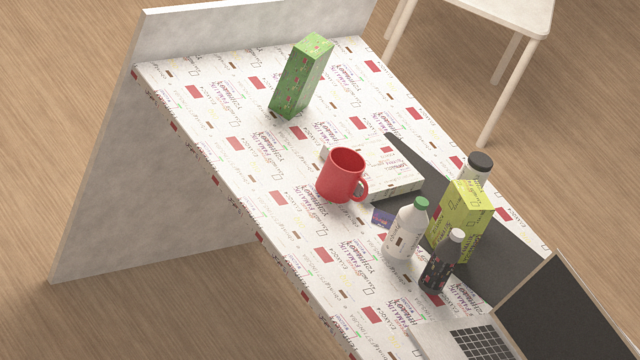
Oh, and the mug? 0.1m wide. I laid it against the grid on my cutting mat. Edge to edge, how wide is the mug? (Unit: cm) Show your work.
Actual span = 10.0 cm (given)
No estimate is needed, so the answer is 10.0 cm.
